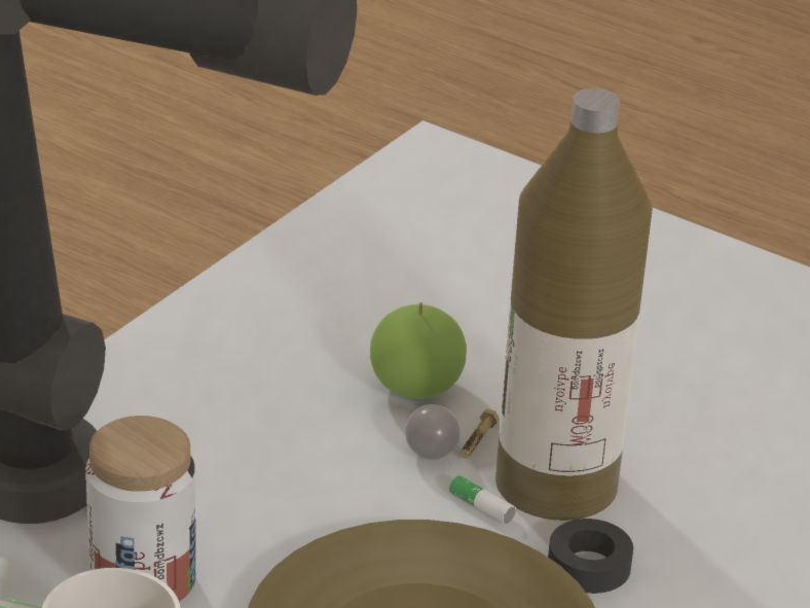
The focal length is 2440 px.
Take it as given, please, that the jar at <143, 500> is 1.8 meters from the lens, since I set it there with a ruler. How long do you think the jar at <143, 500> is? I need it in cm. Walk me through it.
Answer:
Depth: about 180.0 cm (from the question)
Edges: (139, 416), (141, 571)
Span in pixels = sqrt((141 - 139)^2 + (571 - 416)^2) = 155 px
Physical span = depth * span in pixels / focal length = 180.0 * 155 / 2440 = 11.4 cm
